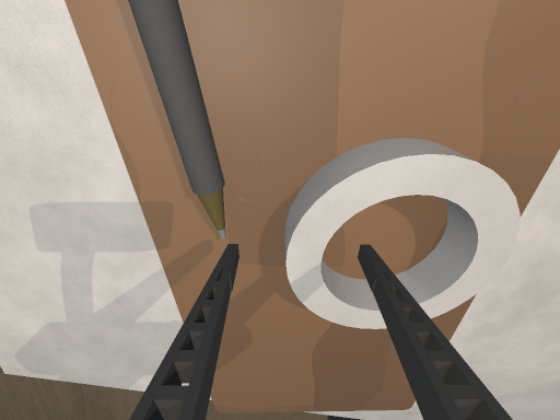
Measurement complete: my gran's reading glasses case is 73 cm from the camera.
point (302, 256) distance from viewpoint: 12.1 cm
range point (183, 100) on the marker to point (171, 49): 1.6 cm
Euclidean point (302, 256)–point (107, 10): 12.6 cm
